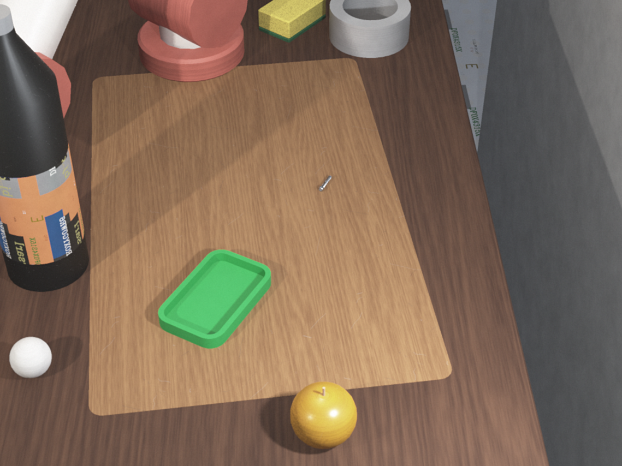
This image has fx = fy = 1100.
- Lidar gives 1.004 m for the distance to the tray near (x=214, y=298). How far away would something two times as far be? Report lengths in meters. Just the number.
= 2.008
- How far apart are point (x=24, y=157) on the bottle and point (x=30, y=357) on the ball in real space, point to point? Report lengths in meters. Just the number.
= 0.167
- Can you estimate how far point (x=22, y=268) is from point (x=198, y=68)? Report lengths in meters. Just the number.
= 0.364
